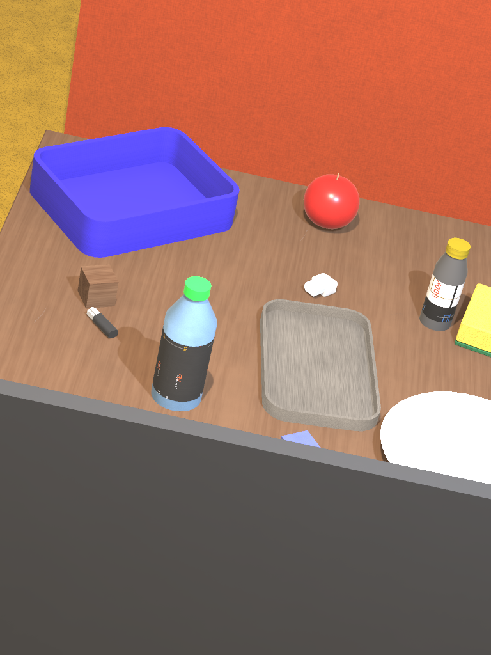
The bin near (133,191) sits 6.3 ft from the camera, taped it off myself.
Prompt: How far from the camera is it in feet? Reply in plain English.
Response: I'll go with the given 6.3 ft.

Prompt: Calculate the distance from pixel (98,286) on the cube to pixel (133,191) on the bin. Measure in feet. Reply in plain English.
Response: It comes to 0.8 ft.

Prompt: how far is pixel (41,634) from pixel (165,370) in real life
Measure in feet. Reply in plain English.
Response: I get 1.1 ft.

